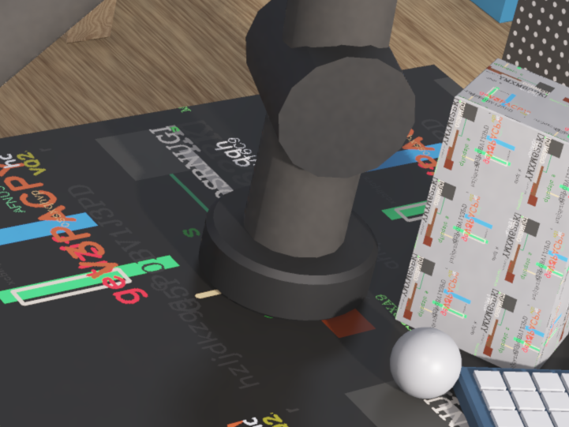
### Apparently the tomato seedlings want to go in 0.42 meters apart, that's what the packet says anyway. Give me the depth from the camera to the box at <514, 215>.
Approx. 1.4 meters.

